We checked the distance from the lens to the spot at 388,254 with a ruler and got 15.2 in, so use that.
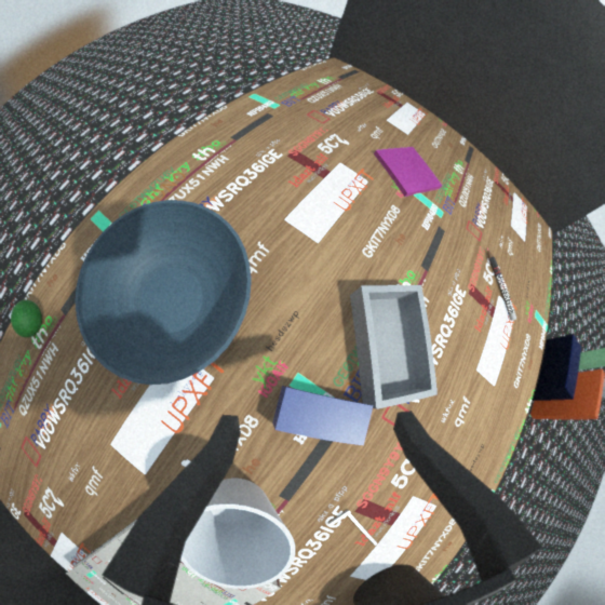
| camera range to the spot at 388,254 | 15.2 in |
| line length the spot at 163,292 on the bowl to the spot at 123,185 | 8.3 in |
